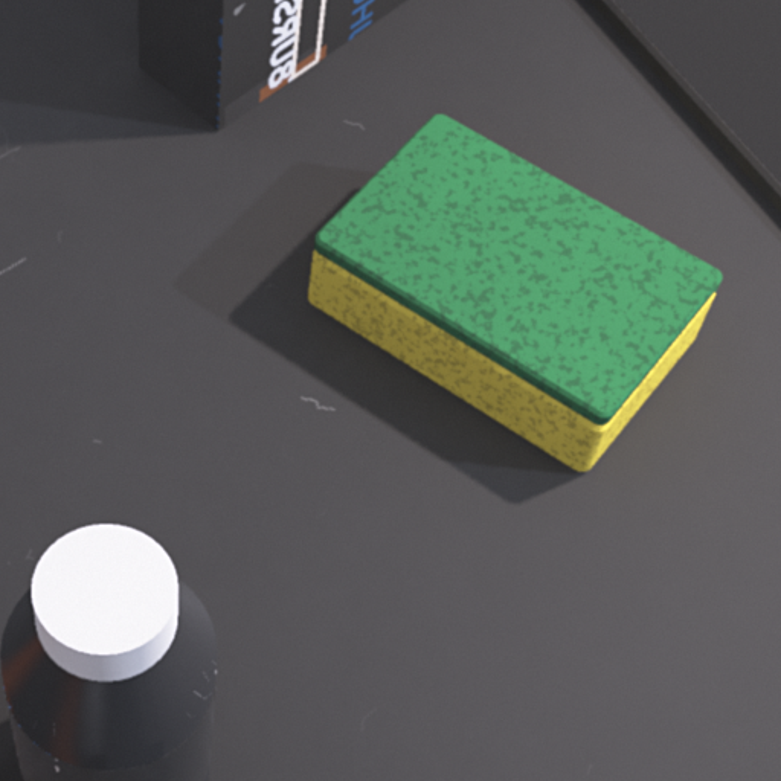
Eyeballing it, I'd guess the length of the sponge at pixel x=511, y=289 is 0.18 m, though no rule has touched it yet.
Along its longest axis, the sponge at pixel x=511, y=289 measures 0.101 m.
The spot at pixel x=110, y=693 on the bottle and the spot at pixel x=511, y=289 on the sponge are 0.189 m apart.
